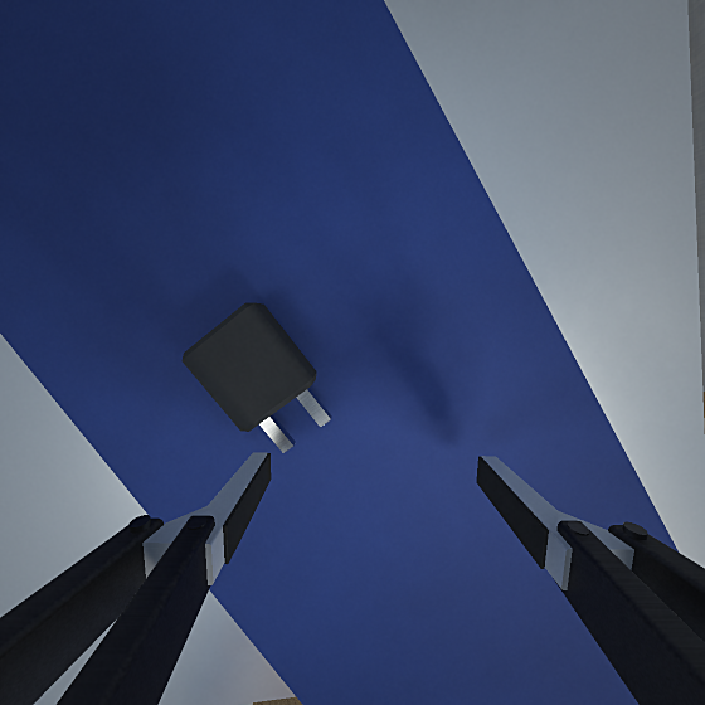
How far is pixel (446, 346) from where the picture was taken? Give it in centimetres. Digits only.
12.9
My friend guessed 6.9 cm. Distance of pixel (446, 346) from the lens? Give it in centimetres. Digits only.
12.9
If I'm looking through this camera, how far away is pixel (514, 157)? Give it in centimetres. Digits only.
11.6
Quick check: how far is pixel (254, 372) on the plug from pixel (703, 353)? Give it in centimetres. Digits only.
60.8
